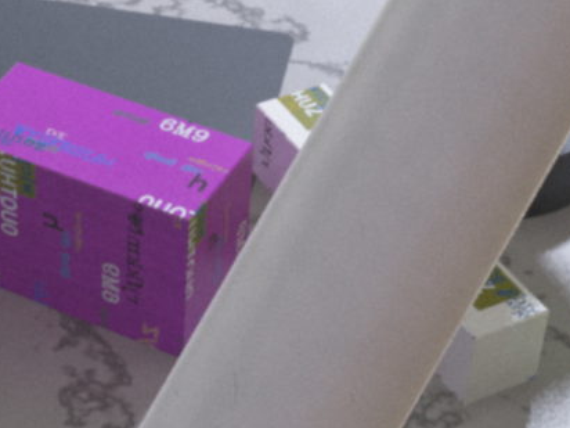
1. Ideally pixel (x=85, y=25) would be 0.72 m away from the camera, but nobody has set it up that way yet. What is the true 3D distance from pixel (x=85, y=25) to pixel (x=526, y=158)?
0.57 m
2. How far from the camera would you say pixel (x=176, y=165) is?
0.87 m
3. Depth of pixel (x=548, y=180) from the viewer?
0.97 m
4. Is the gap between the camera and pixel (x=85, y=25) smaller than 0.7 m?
no
